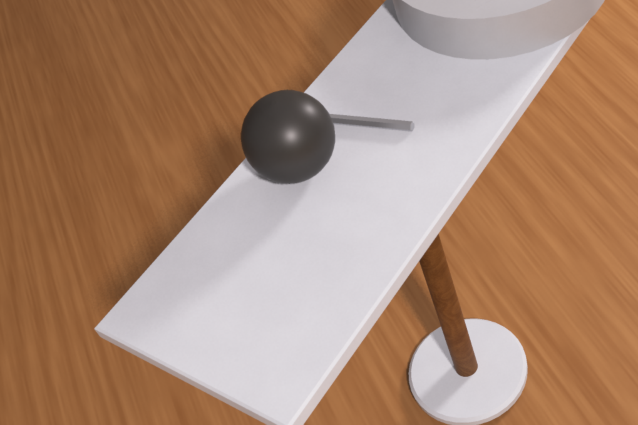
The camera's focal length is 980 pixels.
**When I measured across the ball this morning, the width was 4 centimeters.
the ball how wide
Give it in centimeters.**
4 centimeters.

